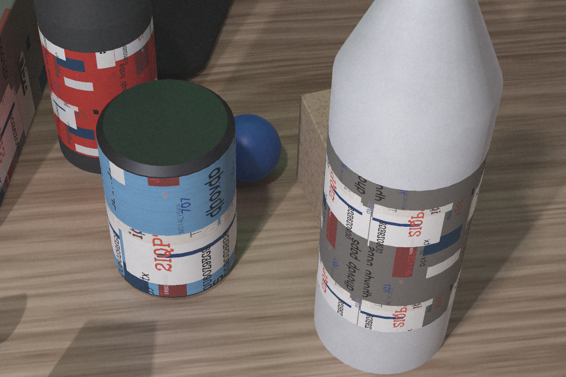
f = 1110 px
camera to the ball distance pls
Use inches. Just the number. 26.6
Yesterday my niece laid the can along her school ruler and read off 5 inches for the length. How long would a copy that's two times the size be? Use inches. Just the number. 10
